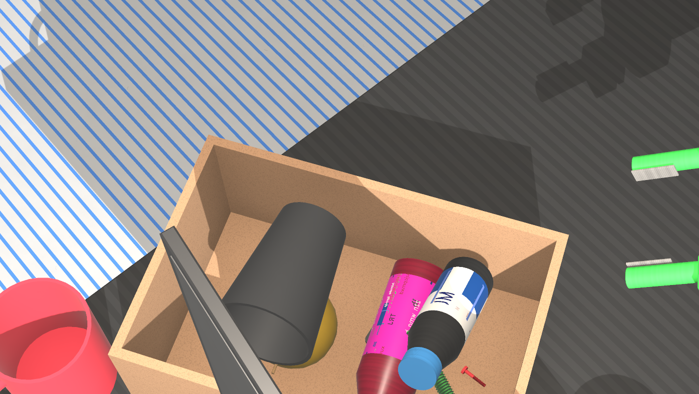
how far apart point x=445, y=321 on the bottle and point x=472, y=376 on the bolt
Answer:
106 mm
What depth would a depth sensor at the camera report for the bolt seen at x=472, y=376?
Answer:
960 mm
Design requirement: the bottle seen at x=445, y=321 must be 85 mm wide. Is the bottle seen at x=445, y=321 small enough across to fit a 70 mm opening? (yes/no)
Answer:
yes
